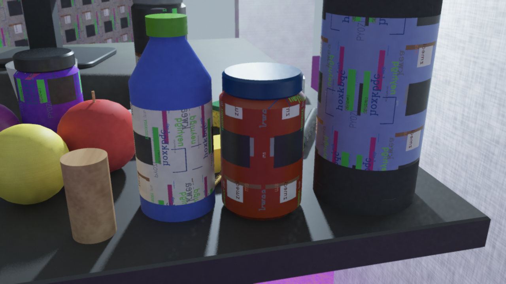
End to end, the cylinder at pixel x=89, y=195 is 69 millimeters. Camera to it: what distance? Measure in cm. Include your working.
Actual size ≈ 6.9 cm (given)
Edges: (82, 148), (97, 242)
Apparent size = √((97 − 82)² + (242 − 148)²) = 95 px
Focal length ≈ 470 px
Depth = focal length × actual size ÷ apparent size = 470 × 6.9 ÷ 95 = 34.1 cm
